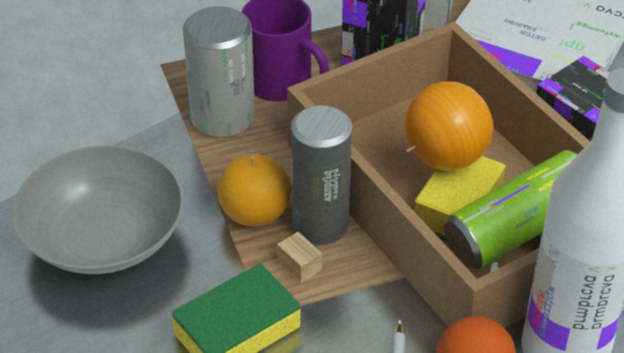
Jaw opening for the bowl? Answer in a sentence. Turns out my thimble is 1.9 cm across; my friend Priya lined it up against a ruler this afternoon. The physical width of the bowl comes out to 15.4 cm.
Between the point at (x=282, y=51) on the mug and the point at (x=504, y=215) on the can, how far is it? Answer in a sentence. Measured in 3D, the distance from the point at (x=504, y=215) on the can to the point at (x=282, y=51) on the mug is 32.2 cm.
